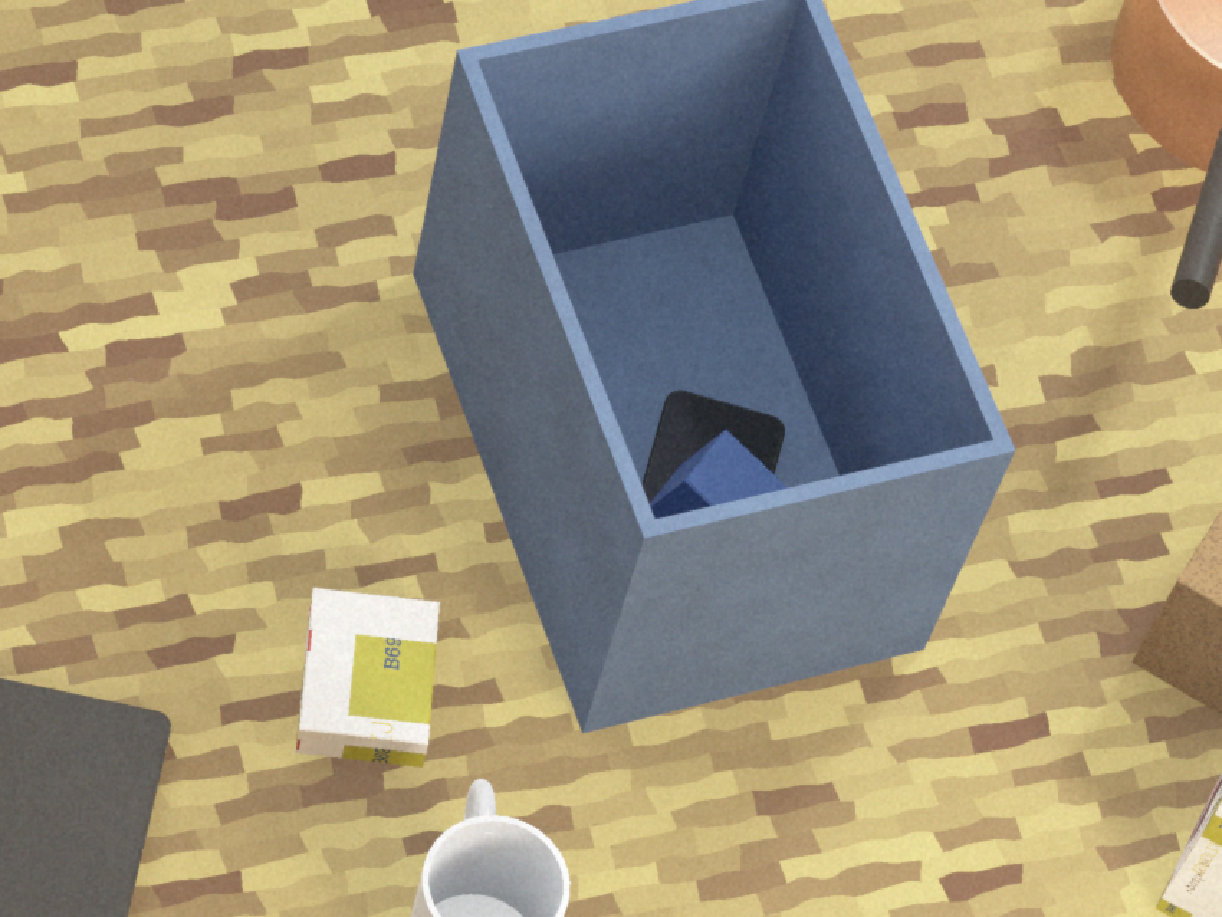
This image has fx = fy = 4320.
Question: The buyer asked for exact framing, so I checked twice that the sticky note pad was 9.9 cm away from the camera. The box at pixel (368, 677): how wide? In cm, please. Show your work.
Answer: Depth ≈ 229.9 cm
Edge pixels: (304, 671), (431, 684)
Span in pixels = √((431 - 304)² + (684 - 671)²) = 128 px
Actual span = depth × span in pixels / focal length = 229.9 × 128 / 4320 = 6.8 cm
